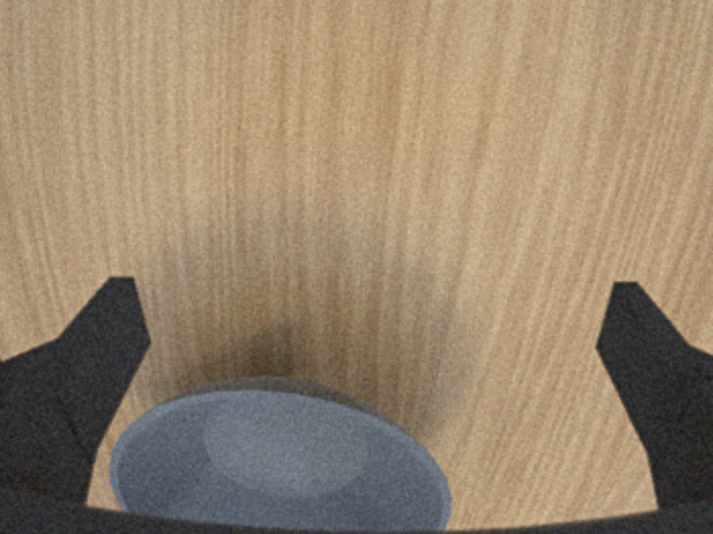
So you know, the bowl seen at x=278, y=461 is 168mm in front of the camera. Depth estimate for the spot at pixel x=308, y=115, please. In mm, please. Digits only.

117

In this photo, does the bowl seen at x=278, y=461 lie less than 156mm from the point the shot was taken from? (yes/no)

No

